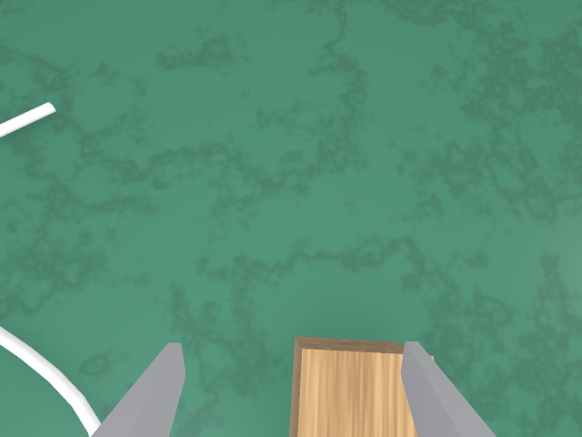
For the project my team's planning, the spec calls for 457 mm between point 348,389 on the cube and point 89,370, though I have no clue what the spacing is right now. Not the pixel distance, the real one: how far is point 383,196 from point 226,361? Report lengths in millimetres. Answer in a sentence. Taking depth into account, point 383,196 and point 226,361 are 103 mm apart.
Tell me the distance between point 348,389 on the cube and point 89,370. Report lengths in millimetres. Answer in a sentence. In the real scene, point 348,389 on the cube and point 89,370 are separated by 108 mm, point to point.
